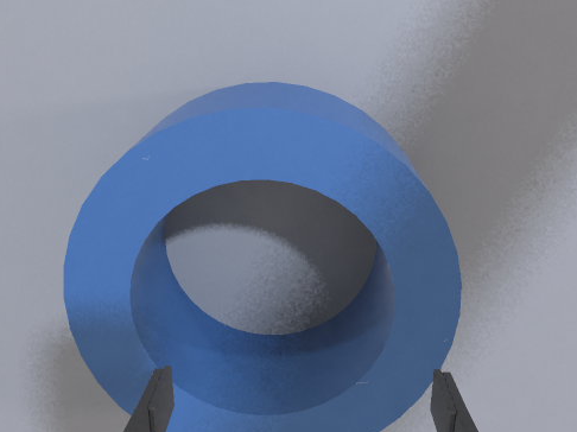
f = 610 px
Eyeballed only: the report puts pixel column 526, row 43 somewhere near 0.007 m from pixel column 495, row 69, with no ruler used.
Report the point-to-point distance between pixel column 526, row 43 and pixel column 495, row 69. around 0.012 m
